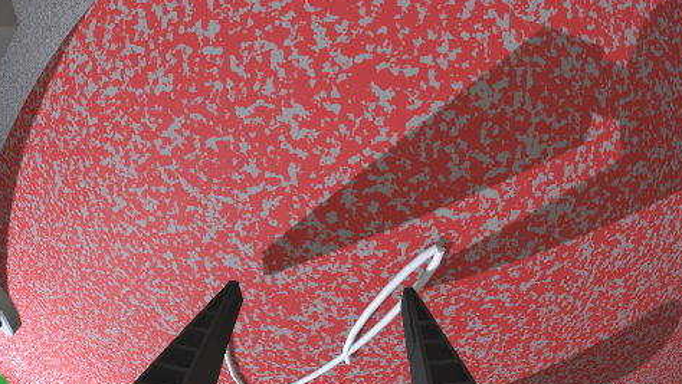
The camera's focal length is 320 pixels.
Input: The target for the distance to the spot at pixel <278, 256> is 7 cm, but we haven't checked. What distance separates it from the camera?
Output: Approximately 12 cm
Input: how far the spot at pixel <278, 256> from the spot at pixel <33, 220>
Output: Approximately 17 cm
